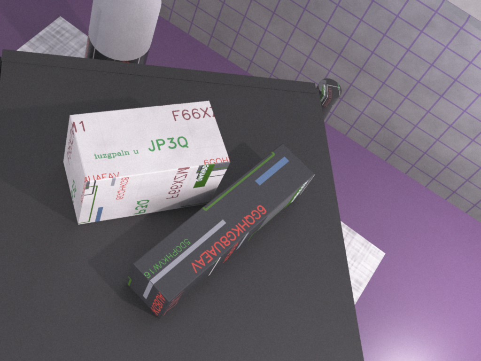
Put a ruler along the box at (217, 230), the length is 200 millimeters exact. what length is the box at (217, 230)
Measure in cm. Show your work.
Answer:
Physical size: about 20.0 cm (given)
Answer: 20.0 cm
